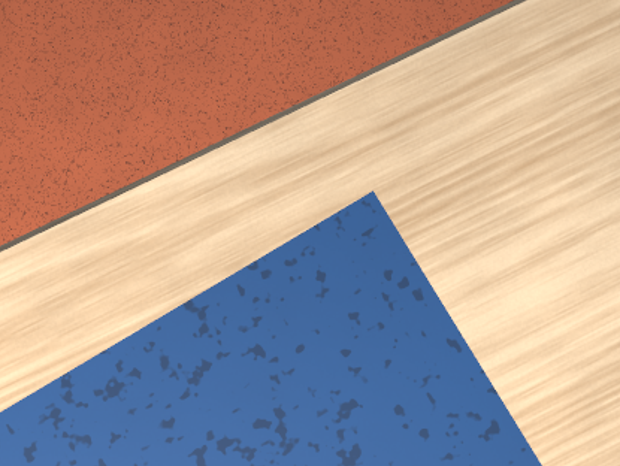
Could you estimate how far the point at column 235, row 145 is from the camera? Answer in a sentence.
The camera is 0.224 m from the point at column 235, row 145.
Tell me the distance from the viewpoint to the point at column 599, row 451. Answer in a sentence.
The point at column 599, row 451 sits about 0.219 m away.
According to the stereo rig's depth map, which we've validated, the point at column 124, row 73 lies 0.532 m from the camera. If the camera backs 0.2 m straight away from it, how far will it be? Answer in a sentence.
Going by the figure you gave, it's 0.732 m.
